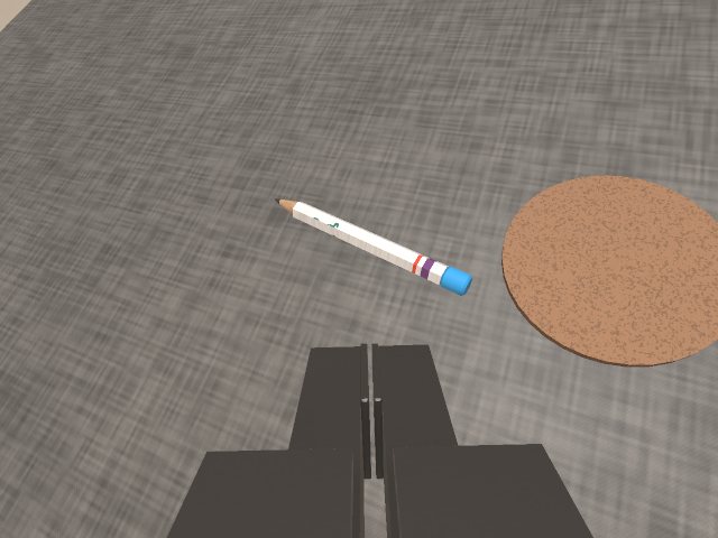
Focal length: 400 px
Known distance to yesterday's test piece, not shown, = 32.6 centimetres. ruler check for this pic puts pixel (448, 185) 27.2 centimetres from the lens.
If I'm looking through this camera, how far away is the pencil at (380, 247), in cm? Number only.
24.8

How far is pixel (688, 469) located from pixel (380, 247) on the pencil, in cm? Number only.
18.3

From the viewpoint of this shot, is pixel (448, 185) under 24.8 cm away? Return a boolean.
False

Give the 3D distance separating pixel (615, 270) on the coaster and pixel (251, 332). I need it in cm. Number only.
21.7

